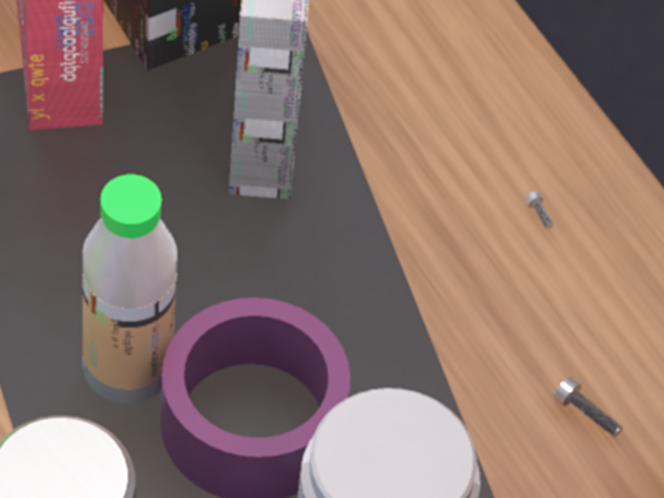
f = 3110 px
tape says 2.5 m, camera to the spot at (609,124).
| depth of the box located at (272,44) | 2.3 m |
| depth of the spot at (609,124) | 2.5 m |
